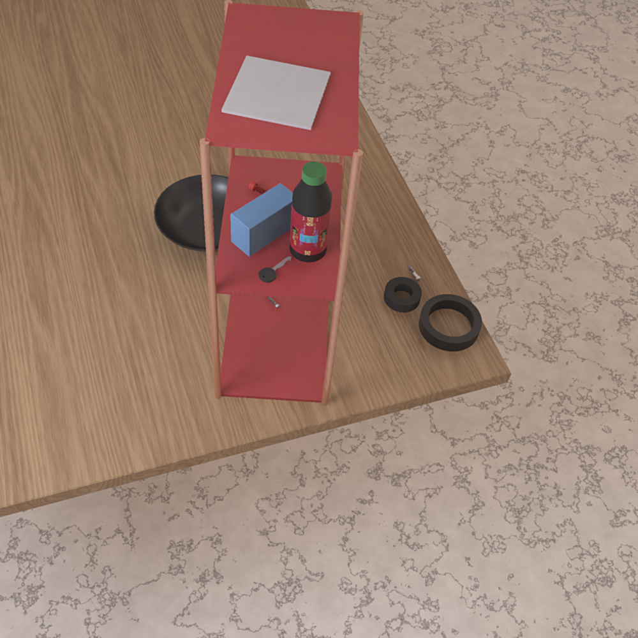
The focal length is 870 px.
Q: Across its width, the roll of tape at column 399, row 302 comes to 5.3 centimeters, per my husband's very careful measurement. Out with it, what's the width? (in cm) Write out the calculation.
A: Physical span ≈ 5.3 cm (your figure)
Answer: 5.3 cm
